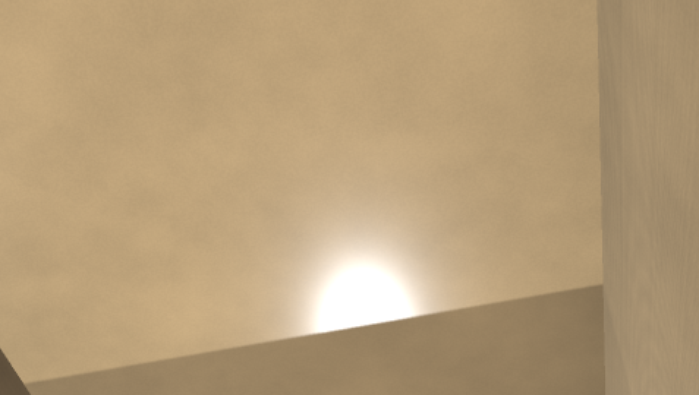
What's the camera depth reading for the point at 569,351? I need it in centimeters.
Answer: 29.9
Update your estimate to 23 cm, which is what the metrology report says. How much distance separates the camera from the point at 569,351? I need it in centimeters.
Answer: 23
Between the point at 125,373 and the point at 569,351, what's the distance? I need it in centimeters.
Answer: 13.9
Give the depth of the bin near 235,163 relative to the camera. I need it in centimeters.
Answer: 18.6
